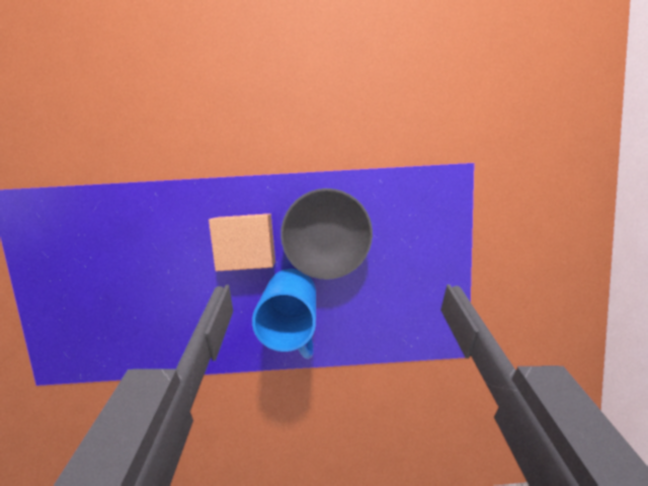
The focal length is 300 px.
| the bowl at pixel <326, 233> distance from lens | 17.4 in. |
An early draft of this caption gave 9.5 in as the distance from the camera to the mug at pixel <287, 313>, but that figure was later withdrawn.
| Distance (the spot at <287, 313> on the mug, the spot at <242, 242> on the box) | 5.2 in. |
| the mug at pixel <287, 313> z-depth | 18.1 in. |
